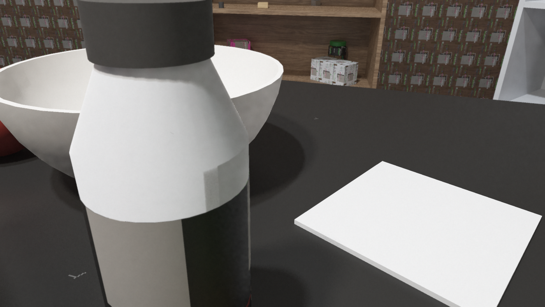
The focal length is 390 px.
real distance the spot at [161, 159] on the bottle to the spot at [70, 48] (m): 3.917
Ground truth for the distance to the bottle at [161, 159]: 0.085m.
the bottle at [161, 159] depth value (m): 0.085
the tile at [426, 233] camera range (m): 0.194
